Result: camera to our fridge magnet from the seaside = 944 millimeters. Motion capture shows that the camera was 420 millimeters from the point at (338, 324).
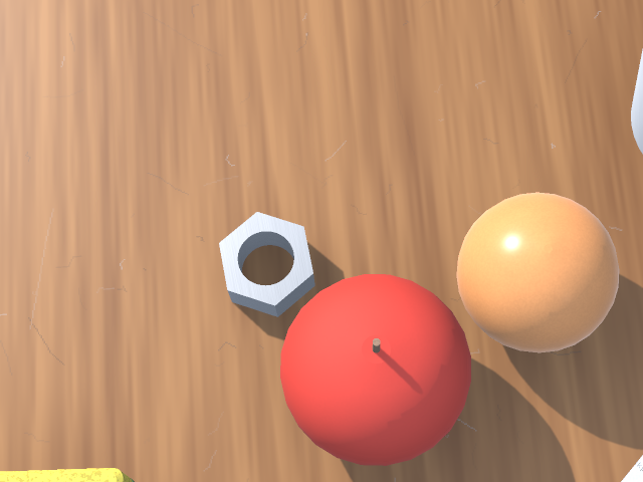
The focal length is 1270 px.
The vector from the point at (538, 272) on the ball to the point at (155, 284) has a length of 149 millimeters.
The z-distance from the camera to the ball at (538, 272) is 426 millimeters.
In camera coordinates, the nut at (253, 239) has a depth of 480 millimeters.
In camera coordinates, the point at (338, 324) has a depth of 420 millimeters.
